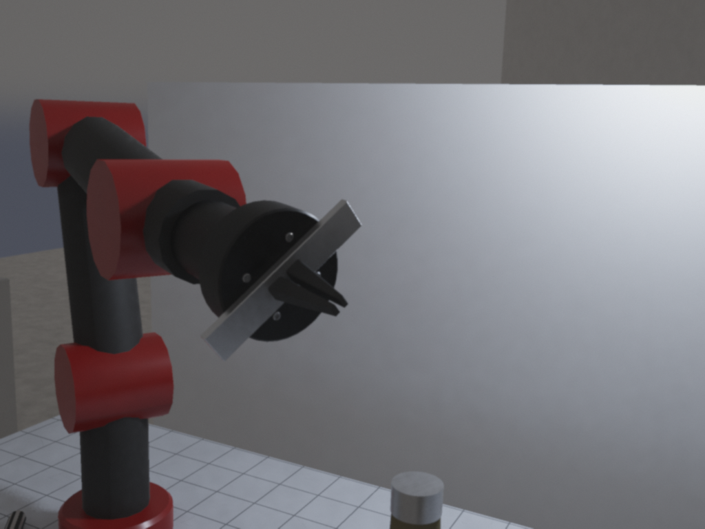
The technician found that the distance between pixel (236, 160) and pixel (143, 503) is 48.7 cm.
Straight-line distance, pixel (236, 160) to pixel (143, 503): 48.7 cm.
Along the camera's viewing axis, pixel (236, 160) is 101.6 cm out.
